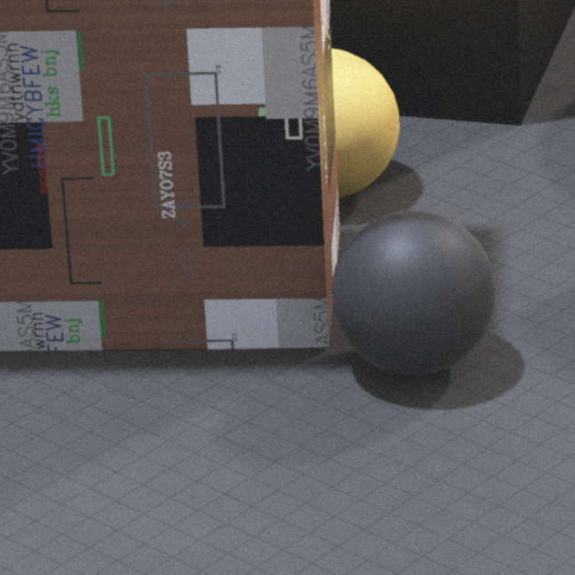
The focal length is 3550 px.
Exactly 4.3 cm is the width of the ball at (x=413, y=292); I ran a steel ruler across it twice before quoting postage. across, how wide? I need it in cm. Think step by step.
Actual size ≈ 4.3 cm (given)
No estimate is needed, so the answer is 4.3 cm.
